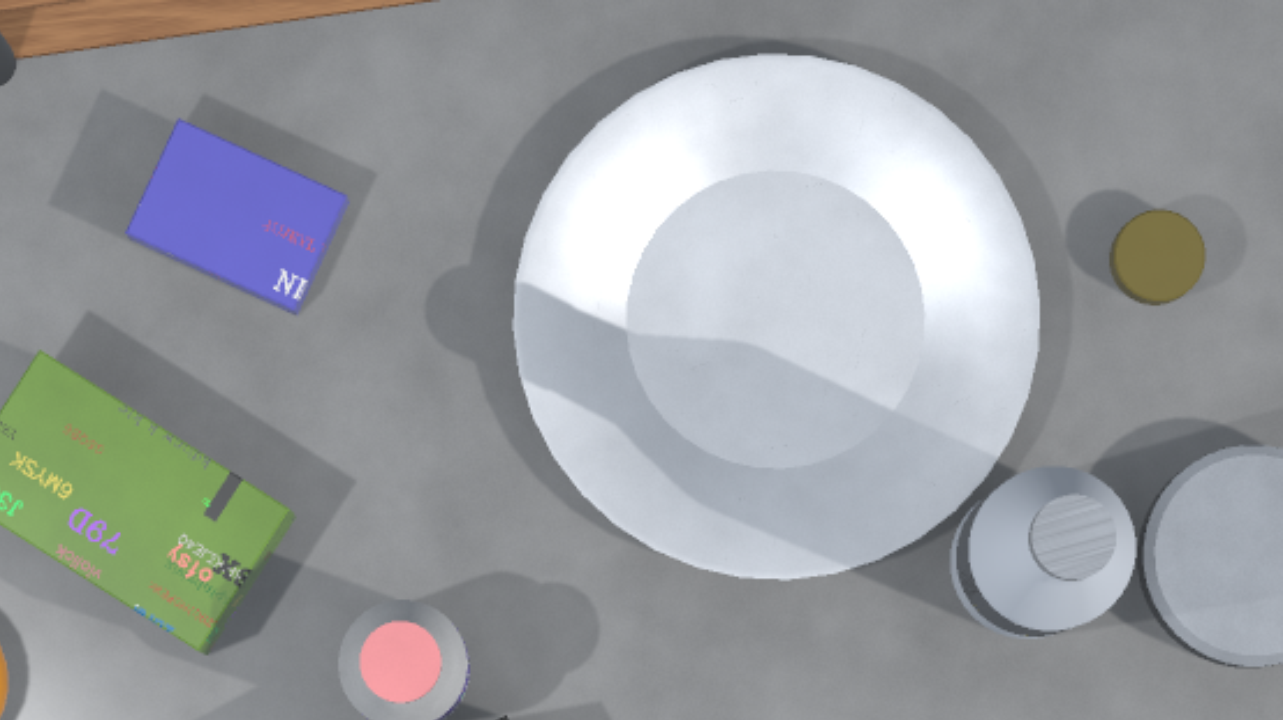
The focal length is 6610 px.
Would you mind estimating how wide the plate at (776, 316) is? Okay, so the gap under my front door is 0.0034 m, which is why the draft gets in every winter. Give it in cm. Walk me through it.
Distance from the camera ≈ 254.4 cm
Opposite edges: (515, 316), (1038, 316)
Size in pixels = 1038 - 515 = 523 px
Real size = distance from the camera * size in pixels / focal length = 254.4 * 523 / 6610 = 20.1 cm
